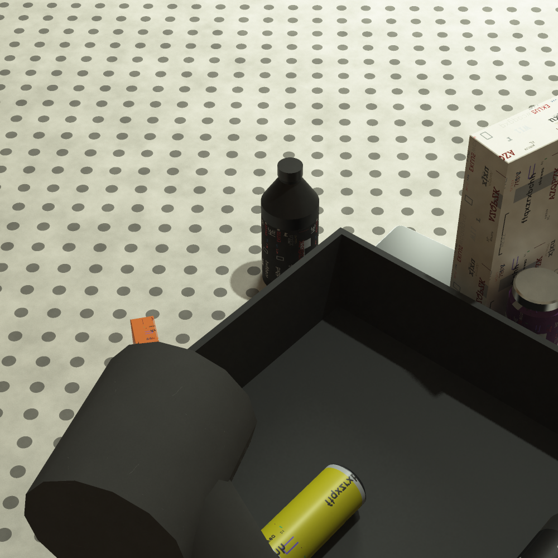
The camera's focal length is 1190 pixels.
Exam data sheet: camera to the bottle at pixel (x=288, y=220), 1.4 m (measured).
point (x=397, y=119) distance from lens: 1.753 m
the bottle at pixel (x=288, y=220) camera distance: 1.4 m
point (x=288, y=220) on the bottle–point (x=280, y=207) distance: 0.017 m
